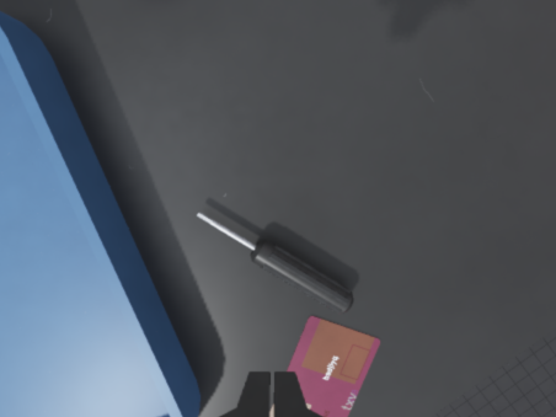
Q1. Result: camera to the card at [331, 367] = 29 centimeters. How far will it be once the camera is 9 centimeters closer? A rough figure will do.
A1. 20 centimeters.

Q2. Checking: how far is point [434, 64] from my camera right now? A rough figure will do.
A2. 26 centimeters.

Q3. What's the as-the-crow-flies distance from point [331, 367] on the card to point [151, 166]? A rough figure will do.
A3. 20 centimeters.

